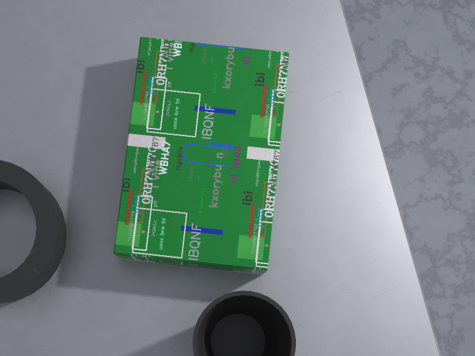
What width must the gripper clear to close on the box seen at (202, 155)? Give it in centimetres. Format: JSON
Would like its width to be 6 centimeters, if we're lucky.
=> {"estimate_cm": 11.4}
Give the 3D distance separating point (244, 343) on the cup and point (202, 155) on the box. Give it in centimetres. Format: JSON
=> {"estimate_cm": 15}
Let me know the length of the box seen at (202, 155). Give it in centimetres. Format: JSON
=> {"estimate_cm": 17}
